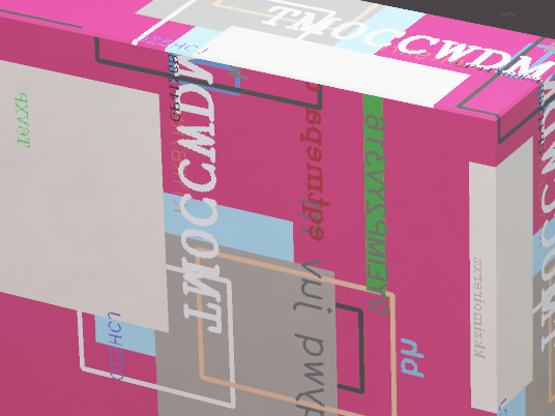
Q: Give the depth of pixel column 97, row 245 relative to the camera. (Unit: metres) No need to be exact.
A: 1.3 meters
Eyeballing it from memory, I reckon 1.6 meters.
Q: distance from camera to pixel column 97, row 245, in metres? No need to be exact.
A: 1.3 meters
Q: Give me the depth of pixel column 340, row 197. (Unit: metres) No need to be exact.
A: 1.3 meters
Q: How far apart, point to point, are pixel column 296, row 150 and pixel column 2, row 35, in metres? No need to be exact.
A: 0.1 meters
